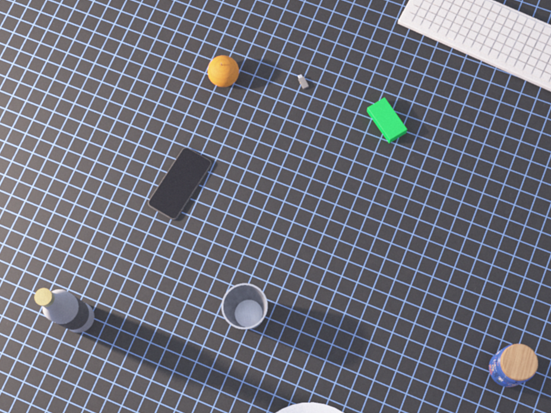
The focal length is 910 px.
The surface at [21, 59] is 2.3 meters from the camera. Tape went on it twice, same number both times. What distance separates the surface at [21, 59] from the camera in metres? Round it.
Based on your figure, 2.3 meters.

